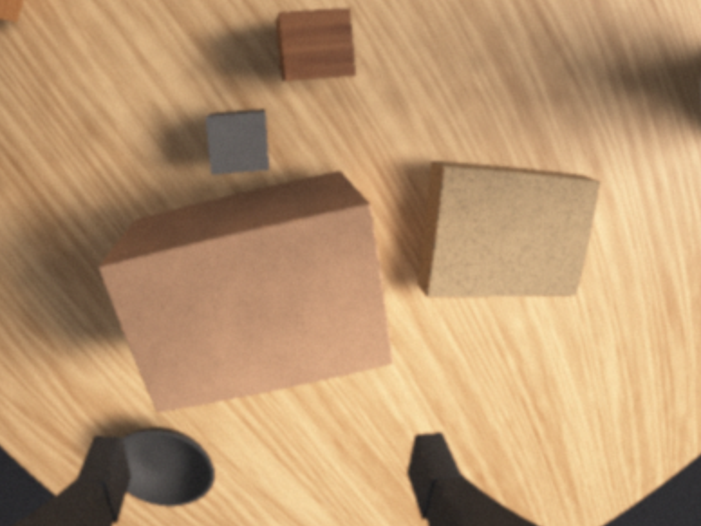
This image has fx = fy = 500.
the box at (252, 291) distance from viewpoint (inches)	9
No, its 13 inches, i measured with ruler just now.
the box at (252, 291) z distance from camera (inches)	13
